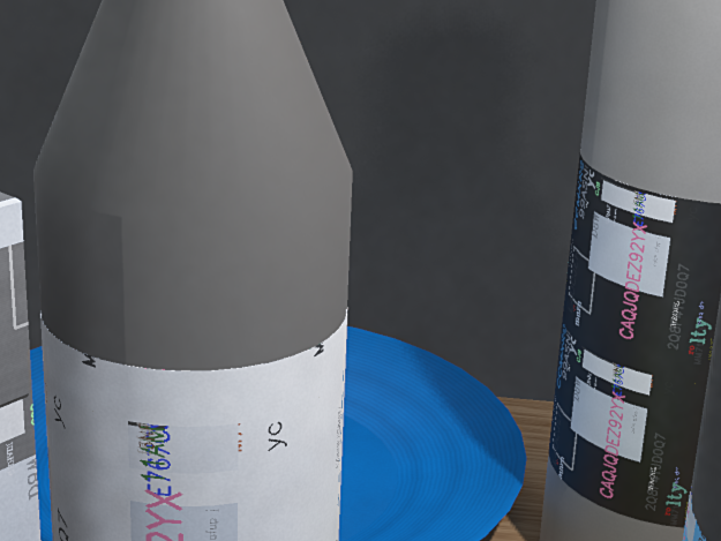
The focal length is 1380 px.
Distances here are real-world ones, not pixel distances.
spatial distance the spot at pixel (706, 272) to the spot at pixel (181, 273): 0.194 meters
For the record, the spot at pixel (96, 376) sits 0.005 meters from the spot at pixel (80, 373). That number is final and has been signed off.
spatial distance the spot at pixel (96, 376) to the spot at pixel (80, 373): 0.005 meters
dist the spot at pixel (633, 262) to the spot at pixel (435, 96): 0.485 meters
